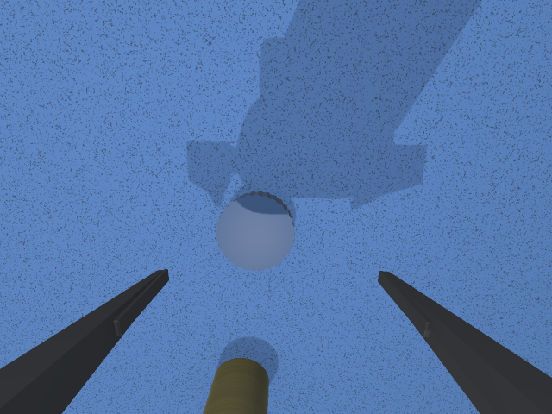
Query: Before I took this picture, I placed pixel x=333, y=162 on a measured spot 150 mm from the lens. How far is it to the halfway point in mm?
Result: 75 mm.
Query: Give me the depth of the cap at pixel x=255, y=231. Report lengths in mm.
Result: About 134 mm.
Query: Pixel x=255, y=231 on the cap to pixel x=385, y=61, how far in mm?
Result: About 139 mm.
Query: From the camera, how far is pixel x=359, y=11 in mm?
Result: About 134 mm.
